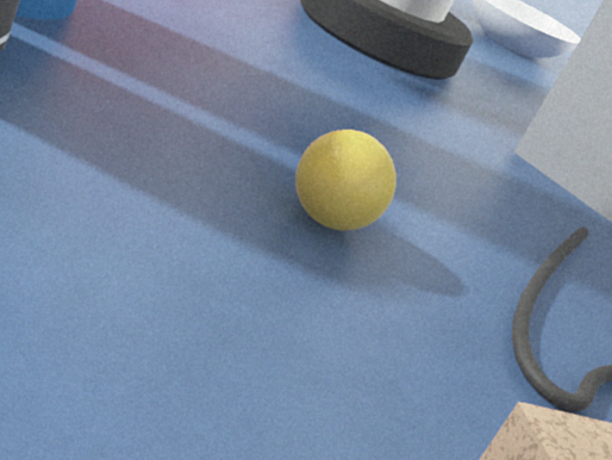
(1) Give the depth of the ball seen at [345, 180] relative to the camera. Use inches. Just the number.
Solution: 15.4
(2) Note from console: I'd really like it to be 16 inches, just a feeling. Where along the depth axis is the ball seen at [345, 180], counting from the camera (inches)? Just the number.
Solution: 15.4
